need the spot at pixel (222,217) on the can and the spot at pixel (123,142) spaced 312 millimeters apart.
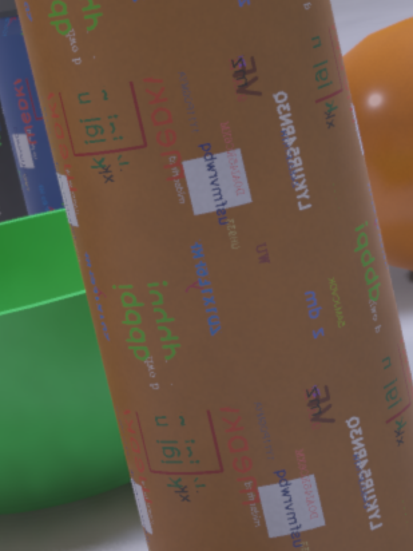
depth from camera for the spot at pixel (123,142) I'd say 335 millimeters.
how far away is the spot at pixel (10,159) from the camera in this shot The camera is 759 millimeters from the spot at pixel (10,159).
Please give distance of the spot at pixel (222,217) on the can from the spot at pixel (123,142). About 20 millimeters, straight-line.
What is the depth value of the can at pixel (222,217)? It's 334 millimeters away.
